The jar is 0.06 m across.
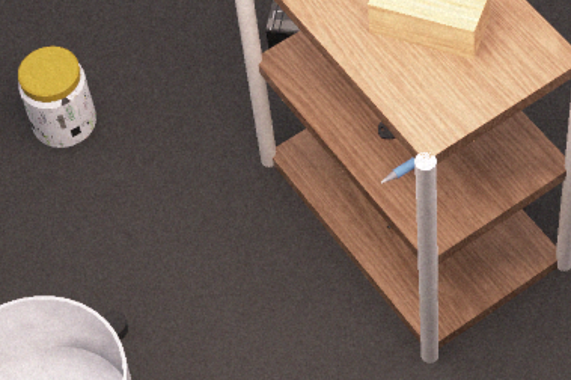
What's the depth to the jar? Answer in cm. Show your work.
Actual span ≈ 6.0 cm, as given
Endpoints: (26, 106), (88, 86)
Apparent span = √((88 - 26)² + (106 - 86)²) = 65 px
Focal length ≈ 1740 px
Distance = focal length × actual span / apparent span = 1740 × 6.0 / 65 = 160.6 cm
